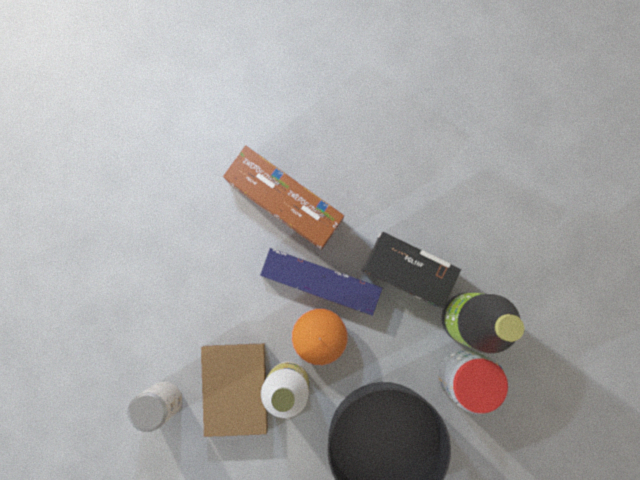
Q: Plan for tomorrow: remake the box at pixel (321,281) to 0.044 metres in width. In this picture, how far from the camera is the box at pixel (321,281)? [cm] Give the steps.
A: True size: about 4.2 cm
Edges: (316, 295), (325, 268)
Size in pixels = sqrt((325 - 316)^2 + (295 - 268)^2) = 28 px
Focal length: about 870 px
Distance from the camera = focal length * true size / size in pixels = 870 * 4.2 / 28 = 130.5 cm
